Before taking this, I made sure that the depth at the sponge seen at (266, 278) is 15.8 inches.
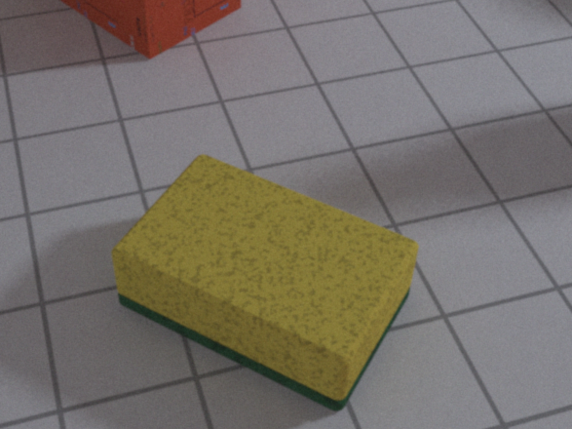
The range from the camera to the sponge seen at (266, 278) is 15.8 inches.
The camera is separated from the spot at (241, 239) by 16.4 inches.
